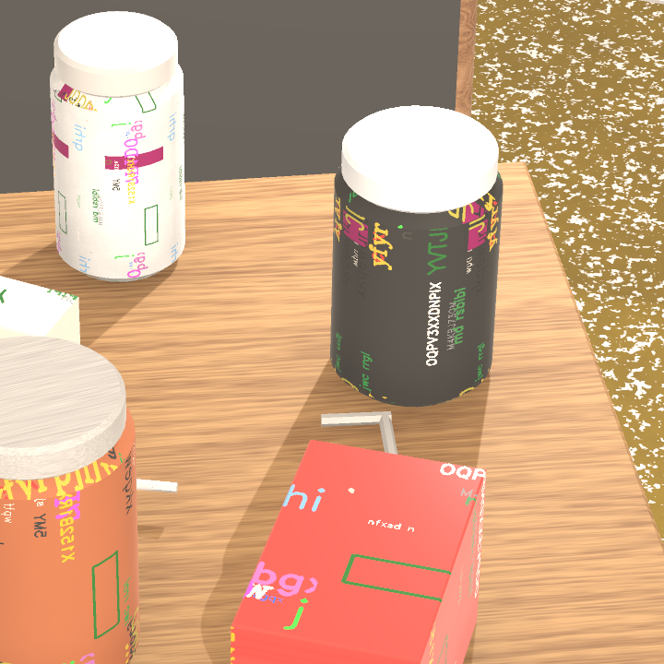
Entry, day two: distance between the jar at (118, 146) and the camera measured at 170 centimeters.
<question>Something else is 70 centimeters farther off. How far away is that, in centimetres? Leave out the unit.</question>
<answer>240</answer>
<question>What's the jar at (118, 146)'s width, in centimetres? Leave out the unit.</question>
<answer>7.7</answer>
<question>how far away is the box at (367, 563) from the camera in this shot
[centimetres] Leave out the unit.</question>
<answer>139.3</answer>
